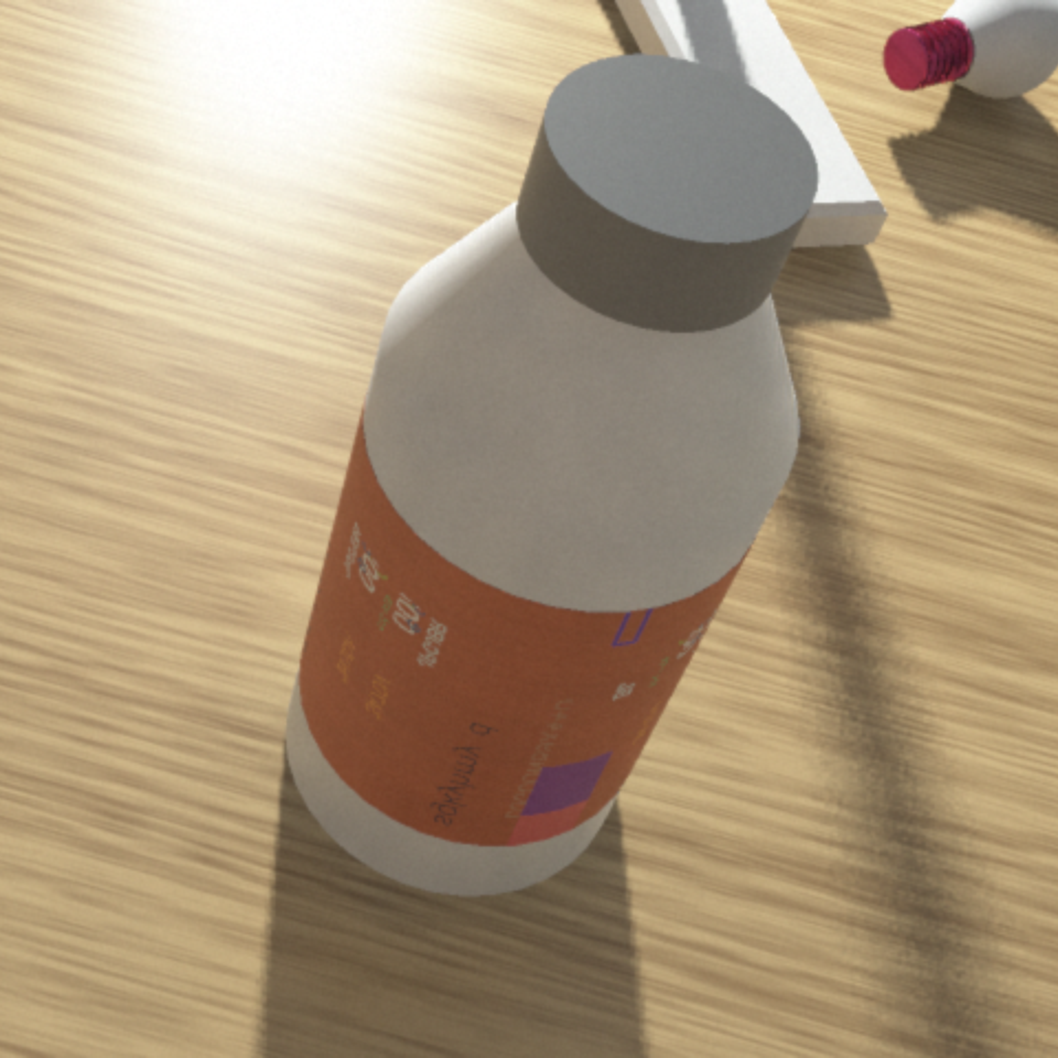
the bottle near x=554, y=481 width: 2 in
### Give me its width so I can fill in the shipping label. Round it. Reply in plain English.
In reality, the bottle near x=554, y=481 is 2 in wide.

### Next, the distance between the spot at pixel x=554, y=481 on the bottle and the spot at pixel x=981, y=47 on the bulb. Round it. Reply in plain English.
A string stretched from the spot at pixel x=554, y=481 on the bottle to the spot at pixel x=981, y=47 on the bulb would measure 10 in.

